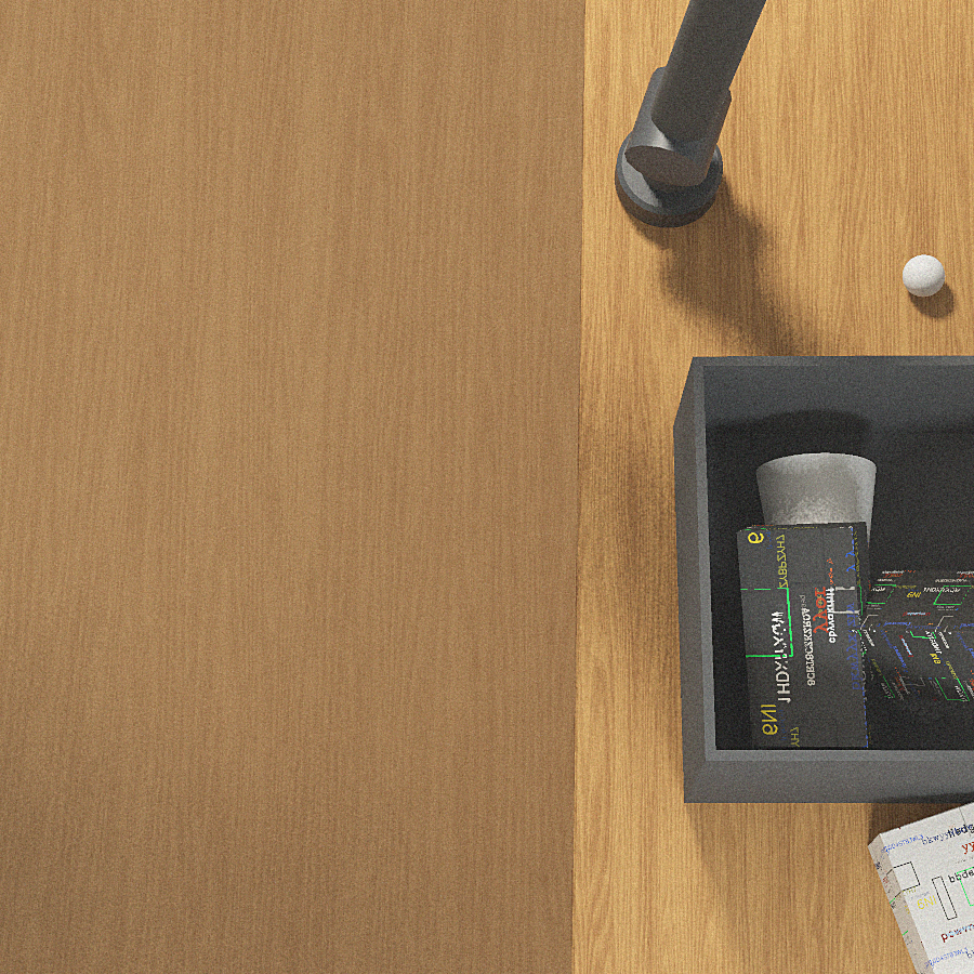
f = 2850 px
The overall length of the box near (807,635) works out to 0.17 metres.
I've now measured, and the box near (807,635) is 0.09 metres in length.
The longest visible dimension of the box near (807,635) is 0.09 metres.
